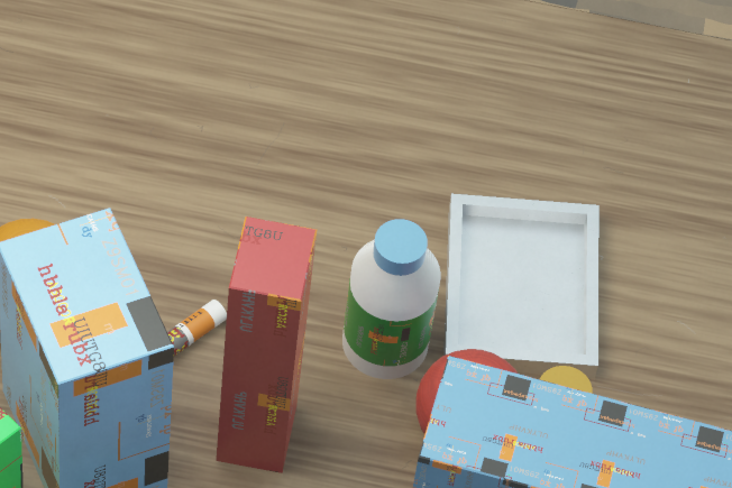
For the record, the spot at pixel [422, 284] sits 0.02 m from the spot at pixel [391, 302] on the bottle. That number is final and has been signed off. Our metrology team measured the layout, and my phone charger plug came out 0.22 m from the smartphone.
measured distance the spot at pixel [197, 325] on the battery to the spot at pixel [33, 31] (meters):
0.24
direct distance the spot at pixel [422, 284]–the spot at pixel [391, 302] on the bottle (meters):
0.02
